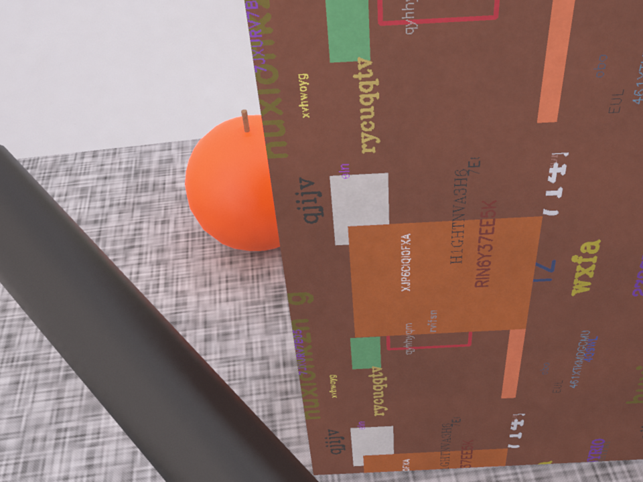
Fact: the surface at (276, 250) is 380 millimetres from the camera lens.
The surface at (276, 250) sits 380 millimetres from the camera.
